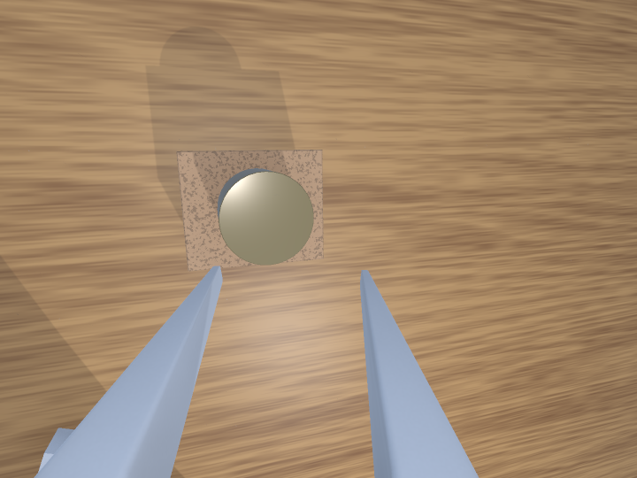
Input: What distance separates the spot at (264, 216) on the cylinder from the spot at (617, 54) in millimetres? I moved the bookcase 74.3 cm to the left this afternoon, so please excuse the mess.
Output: 500 millimeters
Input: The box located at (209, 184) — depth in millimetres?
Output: 263 millimeters
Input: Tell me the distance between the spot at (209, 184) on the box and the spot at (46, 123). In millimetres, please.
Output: 166 millimeters
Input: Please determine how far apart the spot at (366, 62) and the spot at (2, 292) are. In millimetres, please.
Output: 397 millimeters
